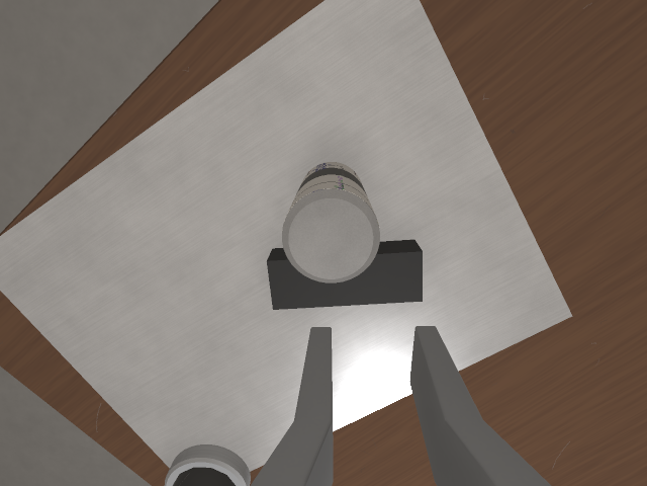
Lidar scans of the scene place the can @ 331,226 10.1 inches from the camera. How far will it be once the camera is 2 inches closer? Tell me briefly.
That comes to 8.1 inches.
